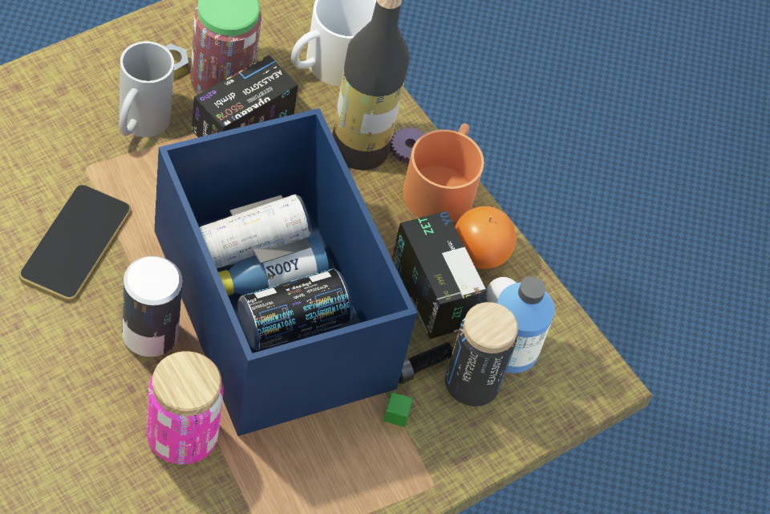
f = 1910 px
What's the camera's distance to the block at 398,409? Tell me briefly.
About 2.21 m.
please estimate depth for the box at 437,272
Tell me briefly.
That's 2.26 m.
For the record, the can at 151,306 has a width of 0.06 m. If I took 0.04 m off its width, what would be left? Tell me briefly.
Going by the figure you gave, it's 0.02 m.
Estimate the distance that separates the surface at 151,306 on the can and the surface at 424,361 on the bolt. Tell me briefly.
It comes to 0.31 m.
